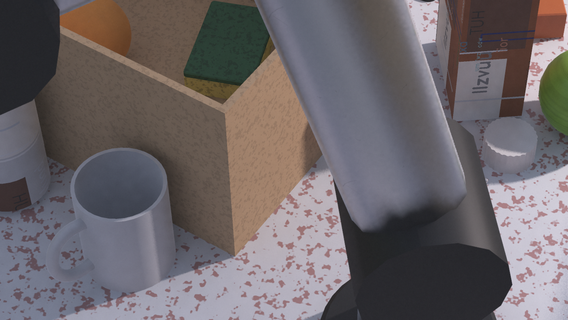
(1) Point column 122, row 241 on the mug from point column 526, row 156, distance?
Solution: 0.35m
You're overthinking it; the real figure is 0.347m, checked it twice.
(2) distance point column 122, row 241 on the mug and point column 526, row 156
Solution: 0.347m
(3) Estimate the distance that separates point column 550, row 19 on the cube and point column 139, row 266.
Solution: 0.446m
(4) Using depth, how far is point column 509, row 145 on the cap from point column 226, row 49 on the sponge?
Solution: 0.262m
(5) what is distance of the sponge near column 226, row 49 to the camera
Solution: 1.261m
